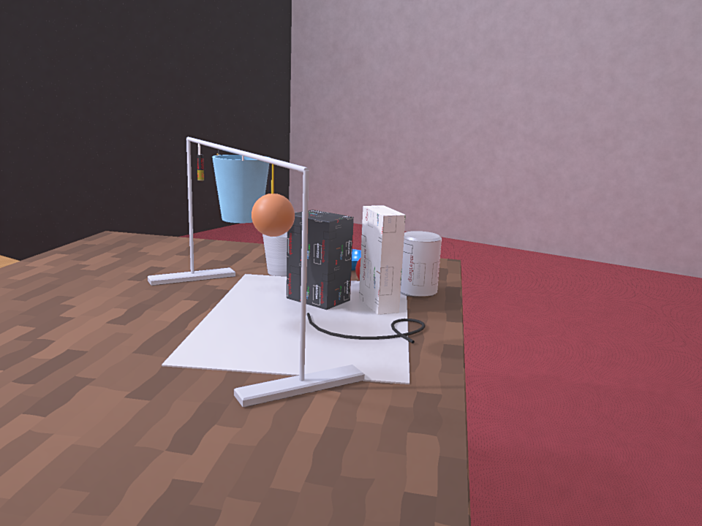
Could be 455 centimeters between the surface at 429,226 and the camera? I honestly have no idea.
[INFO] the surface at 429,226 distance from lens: 468 centimeters
